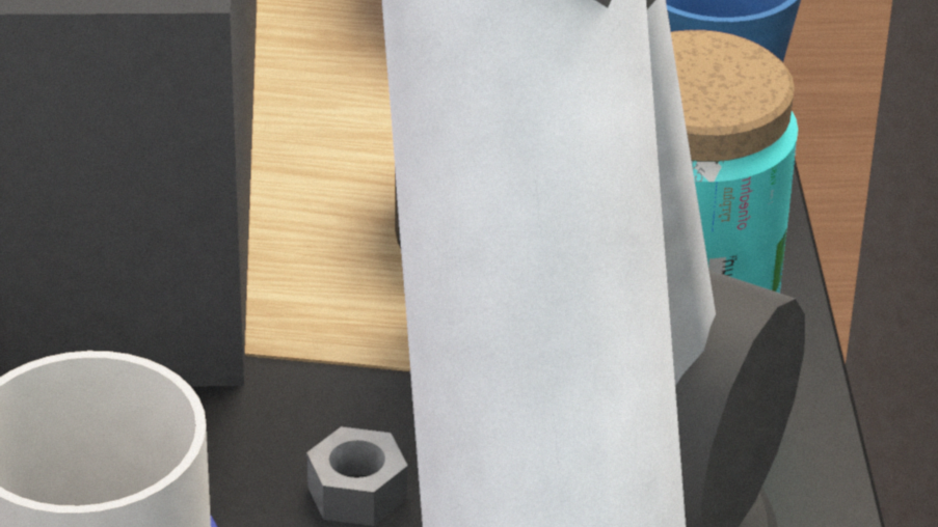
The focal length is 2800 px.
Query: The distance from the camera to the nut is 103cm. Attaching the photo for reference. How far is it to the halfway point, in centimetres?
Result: 51.5cm
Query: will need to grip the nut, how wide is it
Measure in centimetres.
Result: 3.6cm
